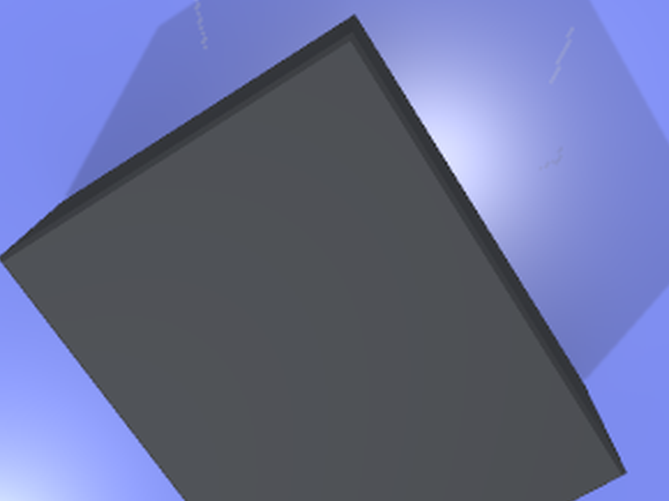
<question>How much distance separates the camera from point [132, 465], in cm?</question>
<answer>18.2 cm</answer>
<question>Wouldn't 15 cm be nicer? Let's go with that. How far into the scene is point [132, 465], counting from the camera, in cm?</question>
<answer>18.2 cm</answer>
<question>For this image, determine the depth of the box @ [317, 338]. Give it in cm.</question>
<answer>13.8 cm</answer>
